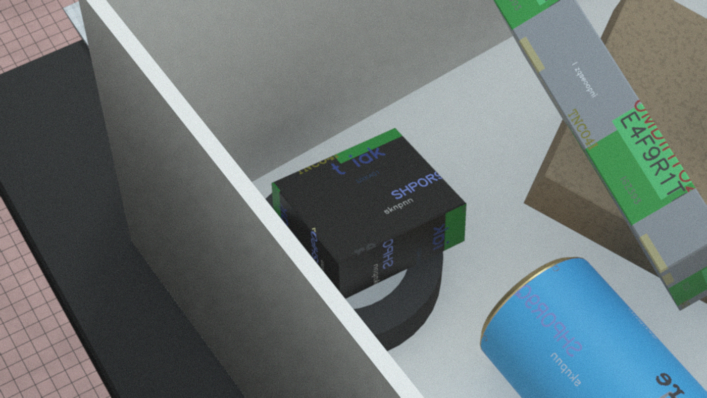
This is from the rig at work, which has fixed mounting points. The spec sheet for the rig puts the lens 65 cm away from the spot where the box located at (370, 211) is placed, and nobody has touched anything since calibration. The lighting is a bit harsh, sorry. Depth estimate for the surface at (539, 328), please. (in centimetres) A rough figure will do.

62

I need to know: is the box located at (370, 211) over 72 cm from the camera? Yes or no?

No.

